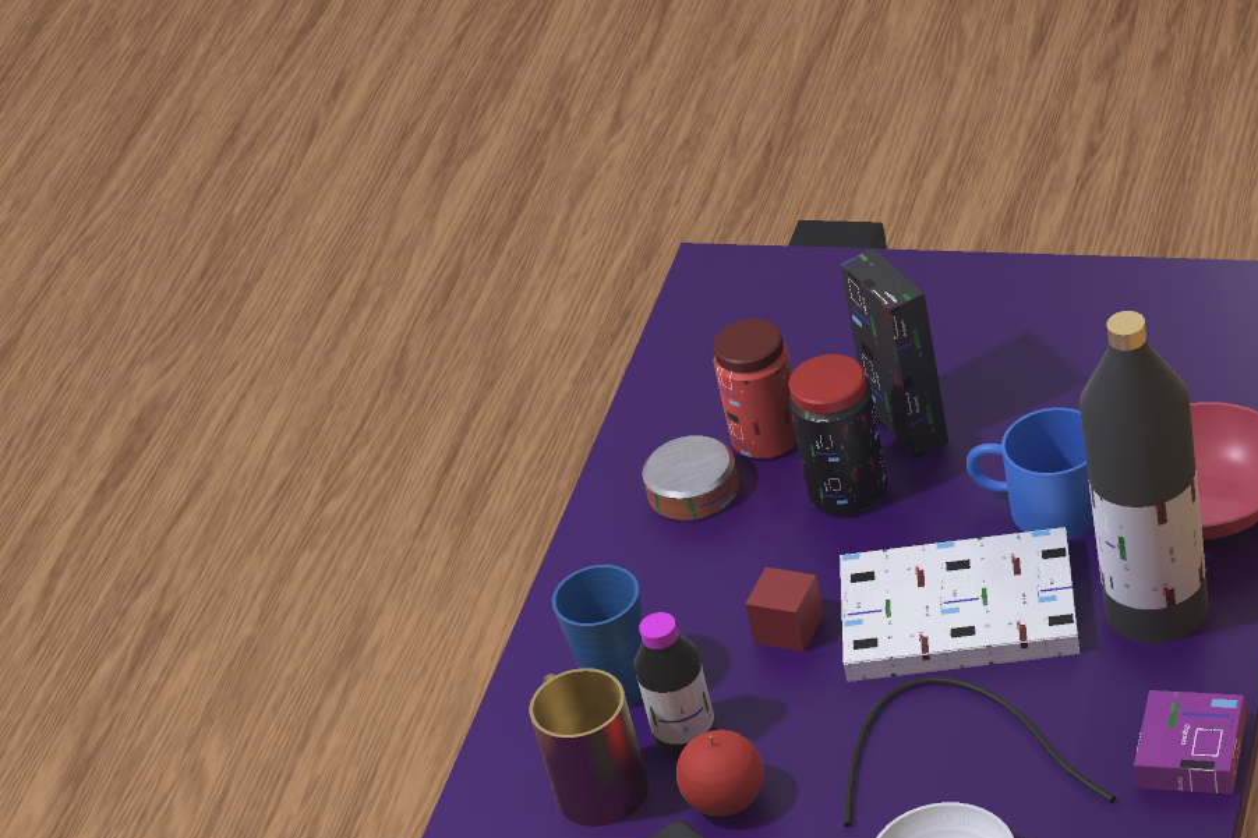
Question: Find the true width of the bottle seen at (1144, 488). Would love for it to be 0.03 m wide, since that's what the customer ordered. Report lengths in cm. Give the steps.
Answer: Depth ~ 257.6 cm
Edges: (1090, 482), (1195, 471)
Size in pixels = sqrt((1195 - 1090)**2 + (482 - 471)**2) = 106 px
Focal length ~ 3180 px
Physical size = depth * size in pixels / focal length = 257.6 * 106 / 3180 = 8.6 cm
